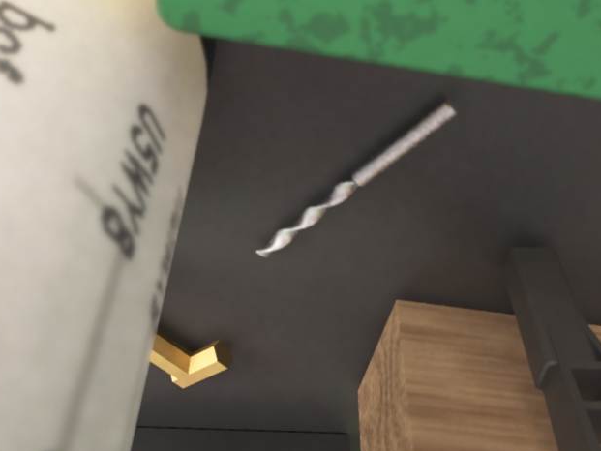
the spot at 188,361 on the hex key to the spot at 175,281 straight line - 28mm
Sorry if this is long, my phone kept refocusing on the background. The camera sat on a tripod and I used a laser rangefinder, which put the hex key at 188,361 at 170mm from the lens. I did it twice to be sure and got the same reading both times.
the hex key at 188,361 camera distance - 170mm
